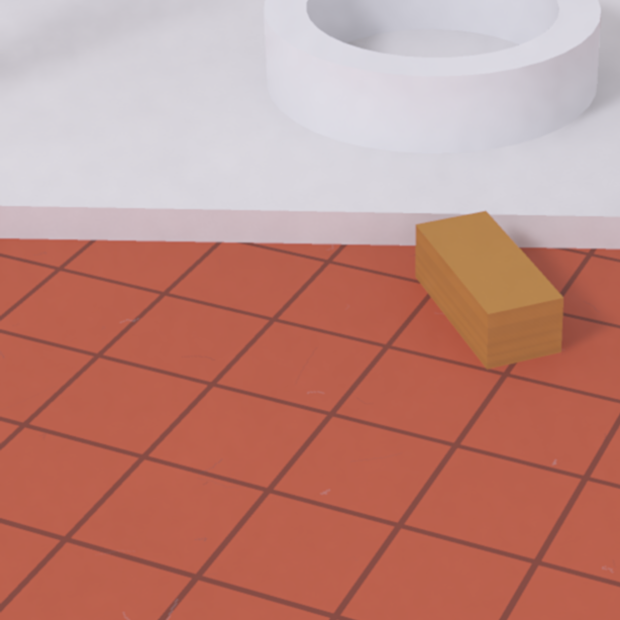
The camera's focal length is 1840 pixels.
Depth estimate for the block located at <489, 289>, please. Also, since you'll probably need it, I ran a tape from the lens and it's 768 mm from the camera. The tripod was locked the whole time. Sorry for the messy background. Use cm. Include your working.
Distance from the camera = 76.8 cm (from the question)
Answer: 76.8 cm
